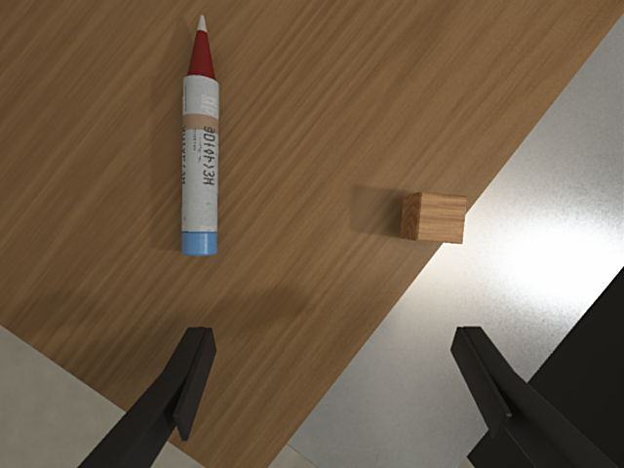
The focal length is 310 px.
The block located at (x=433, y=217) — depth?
~166 millimetres
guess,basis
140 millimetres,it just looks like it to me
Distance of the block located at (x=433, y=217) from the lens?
~166 millimetres
